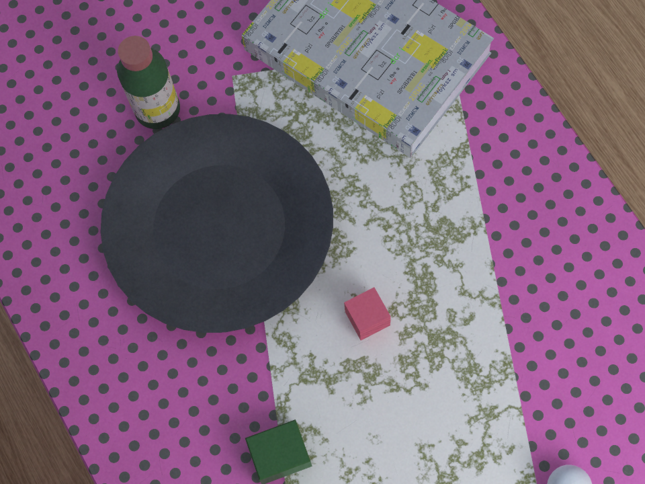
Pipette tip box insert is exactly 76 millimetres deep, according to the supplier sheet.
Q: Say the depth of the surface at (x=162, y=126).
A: 1251 millimetres
